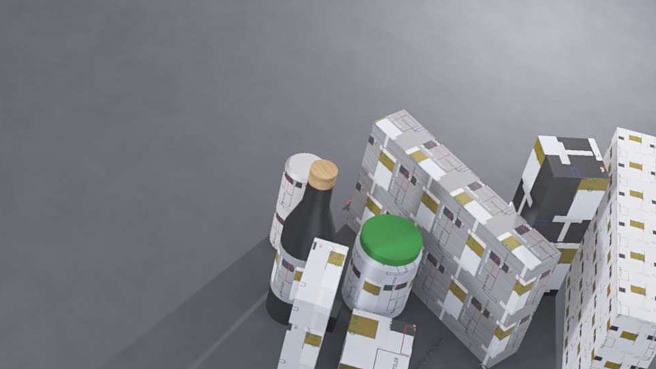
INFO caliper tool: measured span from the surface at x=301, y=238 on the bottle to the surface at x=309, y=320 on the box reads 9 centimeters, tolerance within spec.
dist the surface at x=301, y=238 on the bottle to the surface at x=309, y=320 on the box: 9 centimeters.
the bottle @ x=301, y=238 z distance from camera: 107 centimeters.
